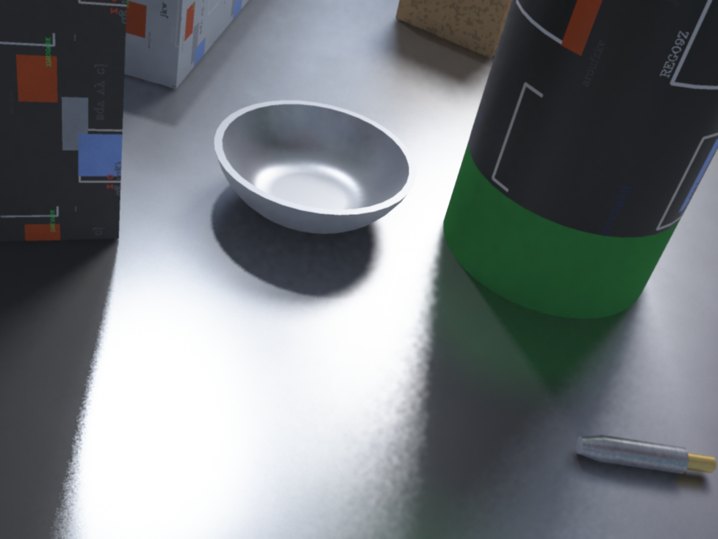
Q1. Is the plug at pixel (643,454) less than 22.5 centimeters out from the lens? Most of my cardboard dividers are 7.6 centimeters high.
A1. no

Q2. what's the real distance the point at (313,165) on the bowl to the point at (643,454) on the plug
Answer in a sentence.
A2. Going straight from the point at (313,165) on the bowl to the point at (643,454) on the plug covers 17.9 centimeters.

